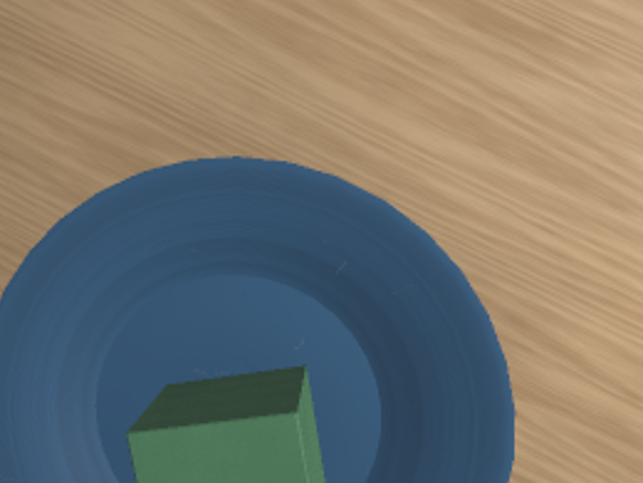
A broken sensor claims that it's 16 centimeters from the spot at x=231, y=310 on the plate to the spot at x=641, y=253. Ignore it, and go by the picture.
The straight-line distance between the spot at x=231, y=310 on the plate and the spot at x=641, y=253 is 12.8 centimeters.
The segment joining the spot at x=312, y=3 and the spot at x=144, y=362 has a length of 13 centimeters.
